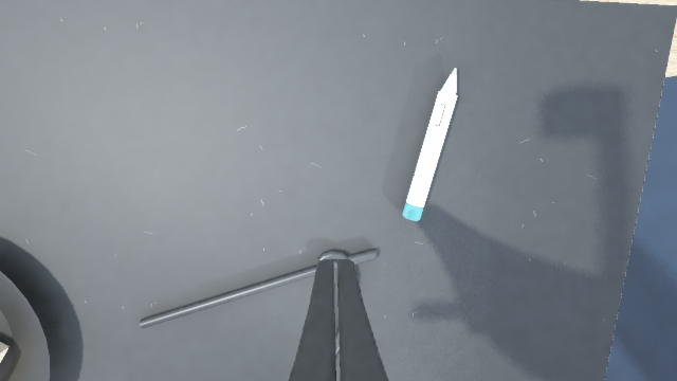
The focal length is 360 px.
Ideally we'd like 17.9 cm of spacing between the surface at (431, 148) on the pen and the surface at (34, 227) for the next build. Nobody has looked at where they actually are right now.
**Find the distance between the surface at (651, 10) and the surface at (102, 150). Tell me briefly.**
roughly 32.1 cm

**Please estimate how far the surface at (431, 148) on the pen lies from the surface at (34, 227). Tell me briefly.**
Looks like 24 cm.

